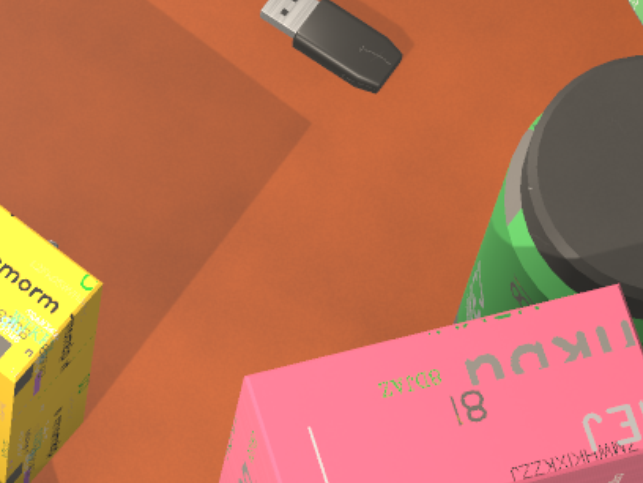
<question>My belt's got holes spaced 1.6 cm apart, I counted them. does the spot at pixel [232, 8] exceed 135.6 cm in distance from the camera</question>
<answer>No.</answer>
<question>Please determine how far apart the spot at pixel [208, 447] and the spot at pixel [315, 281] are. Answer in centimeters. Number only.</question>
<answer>5.7</answer>
